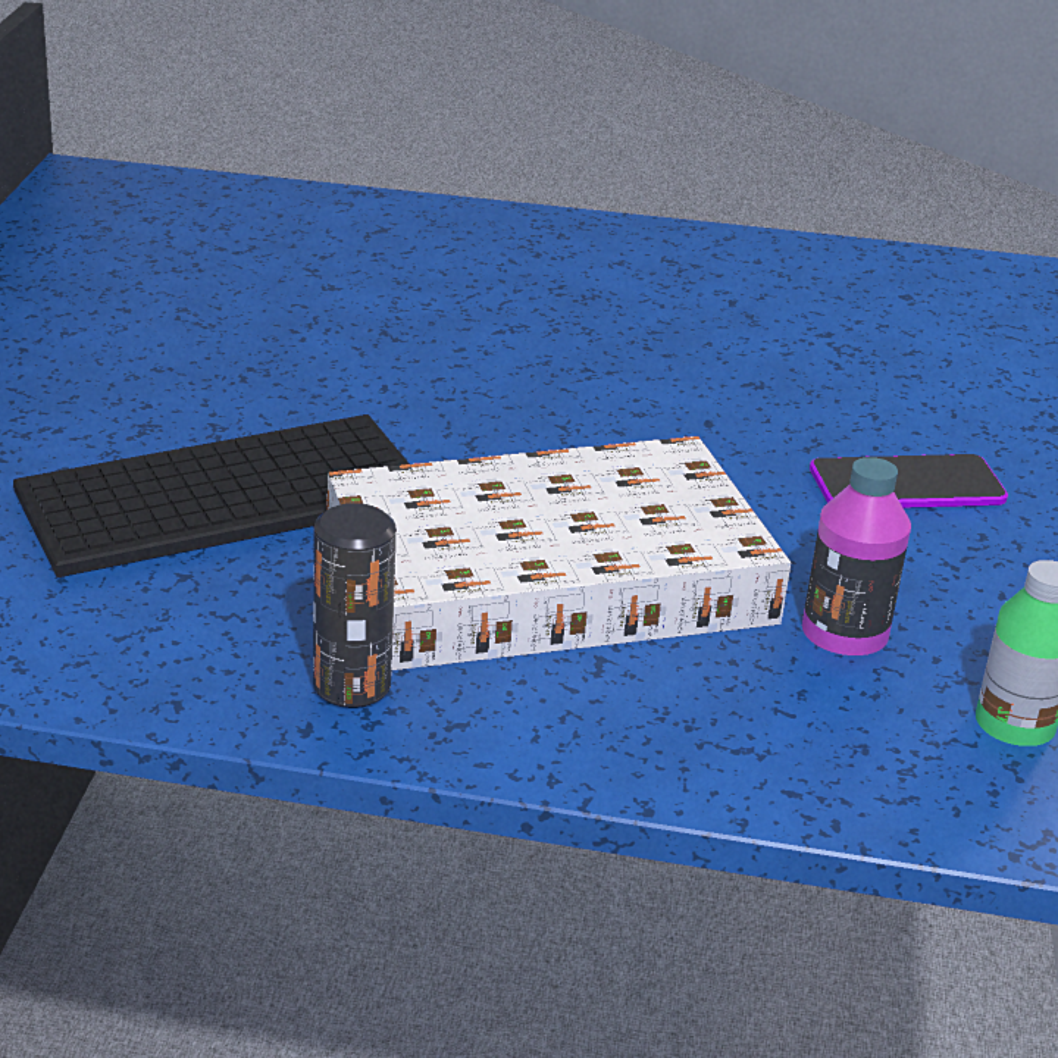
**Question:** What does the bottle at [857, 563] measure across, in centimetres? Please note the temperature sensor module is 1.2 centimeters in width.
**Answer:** 6

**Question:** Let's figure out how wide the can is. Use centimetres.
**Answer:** 5

